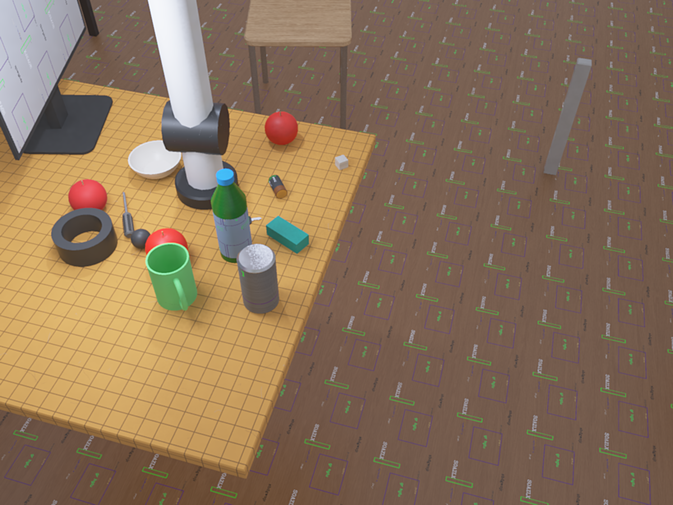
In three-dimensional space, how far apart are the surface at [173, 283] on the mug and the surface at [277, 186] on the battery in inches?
about 13.7 in
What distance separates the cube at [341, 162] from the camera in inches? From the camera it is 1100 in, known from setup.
It looks closer to 57.7 in, so I'd double-check that 1100 in.
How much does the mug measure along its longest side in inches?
about 4.8 in
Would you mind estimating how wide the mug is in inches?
about 2.8 in
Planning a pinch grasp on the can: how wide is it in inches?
about 2.5 in
